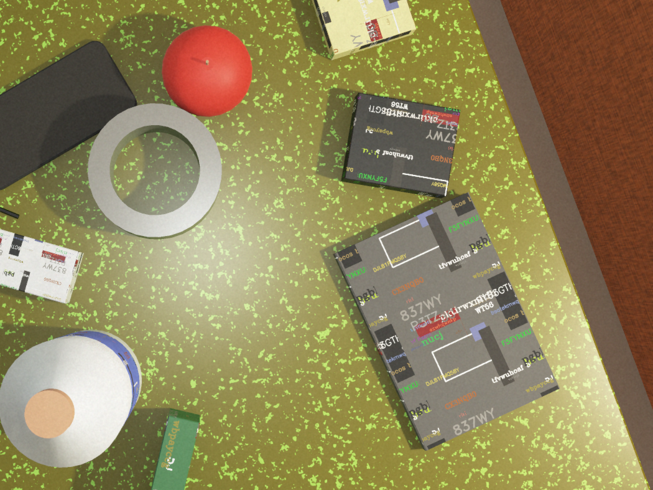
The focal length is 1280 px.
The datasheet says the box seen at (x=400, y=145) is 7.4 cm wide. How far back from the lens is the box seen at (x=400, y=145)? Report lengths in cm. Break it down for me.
Actual span = 7.4 cm (from the question)
Edge pixels: (348, 136), (453, 154)
Apparent span = sqrt((453 - 348)^2 + (154 - 136)^2) = 107 px
Distance = focal length * actual span / apparent span = 1280 * 7.4 / 107 = 88.5 cm
